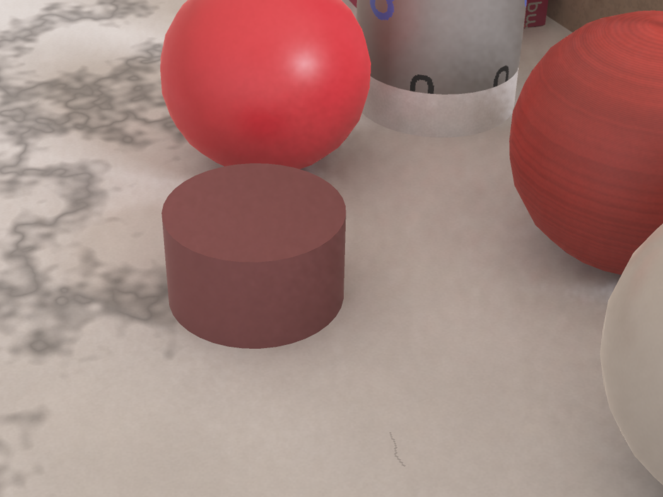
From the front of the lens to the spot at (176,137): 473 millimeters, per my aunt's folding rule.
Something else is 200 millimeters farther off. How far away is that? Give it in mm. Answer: 673 millimeters
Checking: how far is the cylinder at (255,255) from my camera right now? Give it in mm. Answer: 345 millimeters
